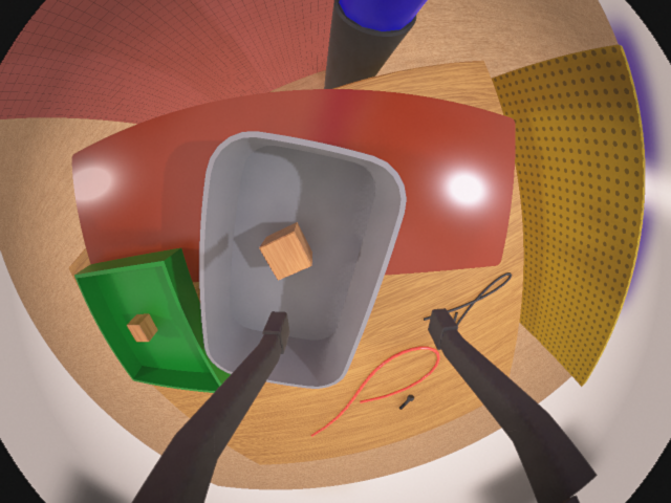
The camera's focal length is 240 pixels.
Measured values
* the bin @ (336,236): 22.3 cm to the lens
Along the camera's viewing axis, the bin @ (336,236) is 22.3 cm out.
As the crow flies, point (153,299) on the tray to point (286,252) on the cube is 20 cm.
